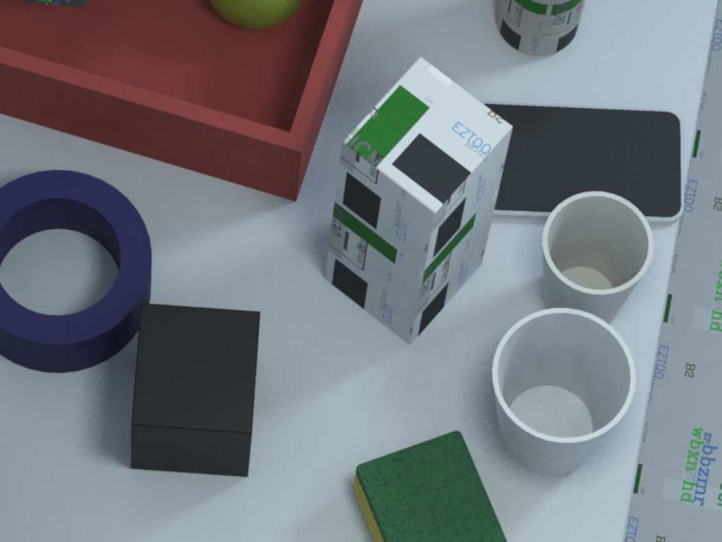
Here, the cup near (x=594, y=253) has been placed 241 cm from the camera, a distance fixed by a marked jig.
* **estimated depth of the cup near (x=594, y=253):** 241 cm
